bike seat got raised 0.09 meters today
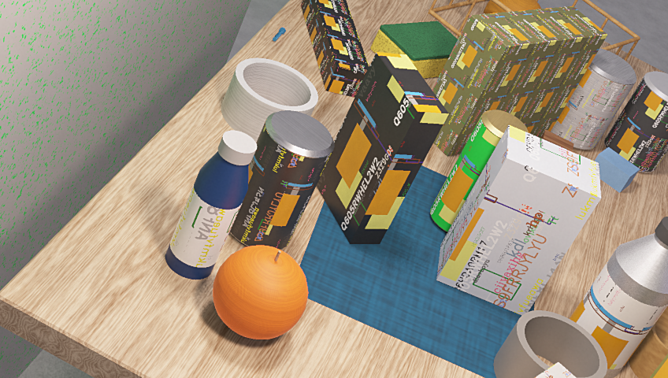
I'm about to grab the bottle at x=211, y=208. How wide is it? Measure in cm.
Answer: Roughly 4.4 cm.
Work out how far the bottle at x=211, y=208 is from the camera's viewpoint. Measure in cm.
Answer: 105.5 cm from the camera.
